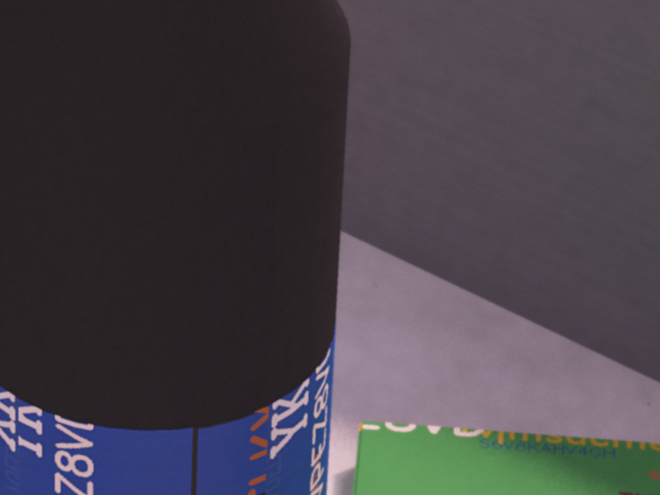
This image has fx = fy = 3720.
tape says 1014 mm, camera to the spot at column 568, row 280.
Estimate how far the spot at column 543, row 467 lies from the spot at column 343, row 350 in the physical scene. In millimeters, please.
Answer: 85
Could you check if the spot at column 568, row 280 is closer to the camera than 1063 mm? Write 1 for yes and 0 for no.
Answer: 1
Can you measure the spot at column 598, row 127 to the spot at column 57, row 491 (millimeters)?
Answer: 260
